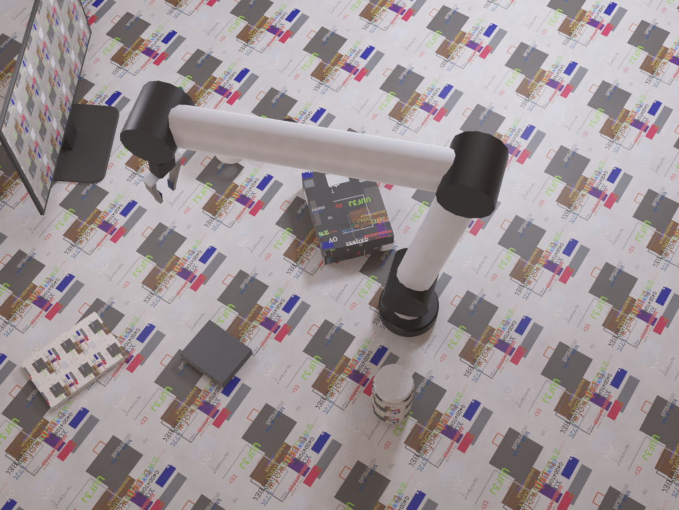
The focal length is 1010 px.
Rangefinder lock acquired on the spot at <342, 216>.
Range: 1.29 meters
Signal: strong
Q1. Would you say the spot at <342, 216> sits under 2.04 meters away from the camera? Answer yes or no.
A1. Yes.

